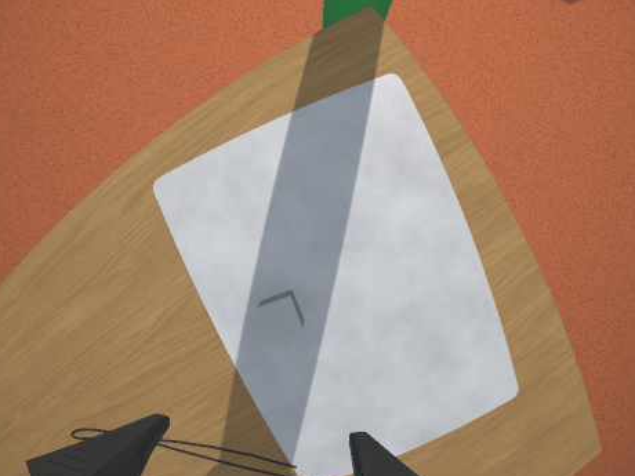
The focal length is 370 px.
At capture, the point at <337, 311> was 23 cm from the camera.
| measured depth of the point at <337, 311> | 23 cm |
